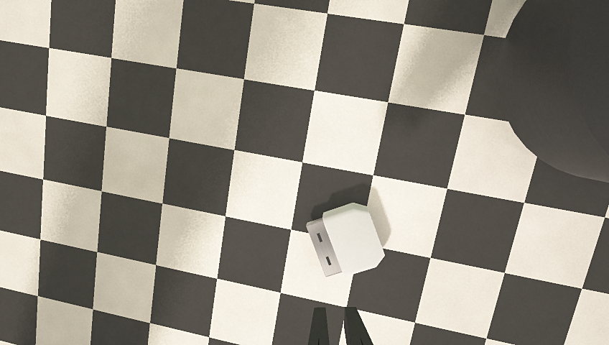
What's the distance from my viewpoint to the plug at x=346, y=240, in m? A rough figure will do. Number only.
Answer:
0.16
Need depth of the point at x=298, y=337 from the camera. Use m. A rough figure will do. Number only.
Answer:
0.18
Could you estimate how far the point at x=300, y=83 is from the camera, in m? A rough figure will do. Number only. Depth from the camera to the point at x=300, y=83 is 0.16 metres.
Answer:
0.16
